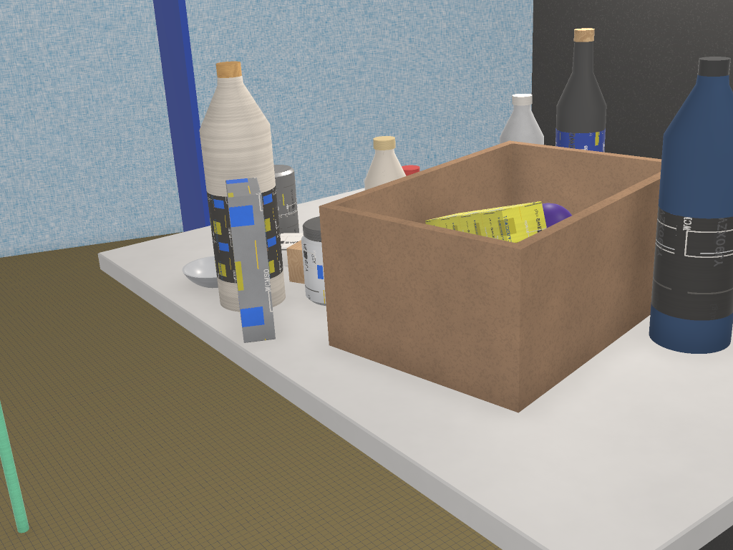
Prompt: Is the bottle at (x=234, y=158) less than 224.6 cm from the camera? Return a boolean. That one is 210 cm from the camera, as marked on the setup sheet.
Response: true

